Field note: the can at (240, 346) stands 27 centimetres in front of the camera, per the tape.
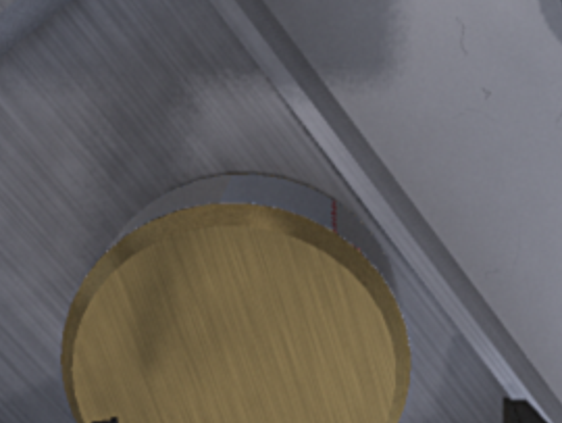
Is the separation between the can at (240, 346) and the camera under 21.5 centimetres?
No.
